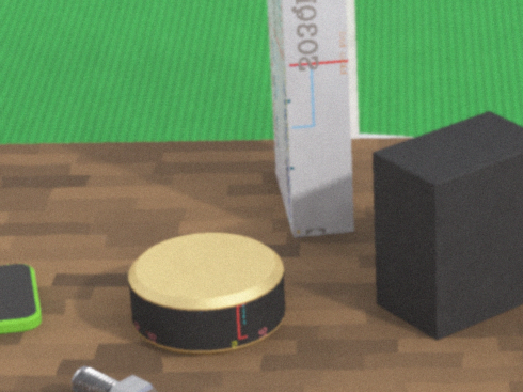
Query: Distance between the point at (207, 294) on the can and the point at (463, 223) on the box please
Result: 0.14 metres
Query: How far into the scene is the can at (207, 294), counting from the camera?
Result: 1.24 metres
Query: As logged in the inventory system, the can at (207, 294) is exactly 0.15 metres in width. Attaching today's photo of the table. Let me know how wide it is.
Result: 0.15 metres
